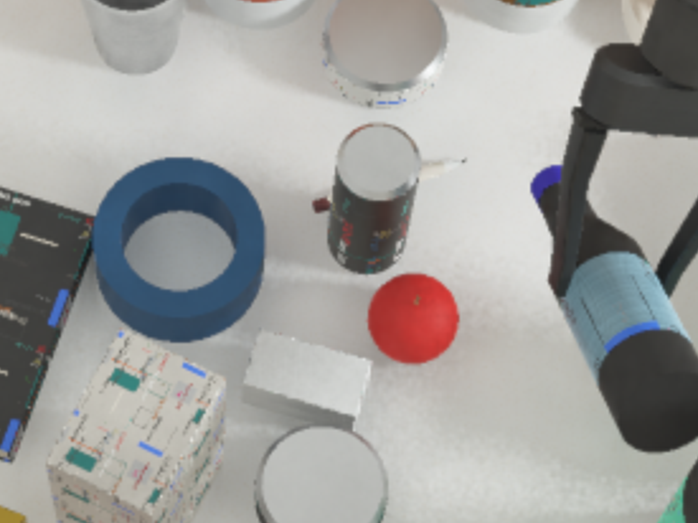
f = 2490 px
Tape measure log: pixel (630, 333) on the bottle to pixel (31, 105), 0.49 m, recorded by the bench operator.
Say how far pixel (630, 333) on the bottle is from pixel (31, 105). 0.49 m
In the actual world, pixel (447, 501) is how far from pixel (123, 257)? About 0.27 m
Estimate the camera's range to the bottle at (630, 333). About 1.45 m
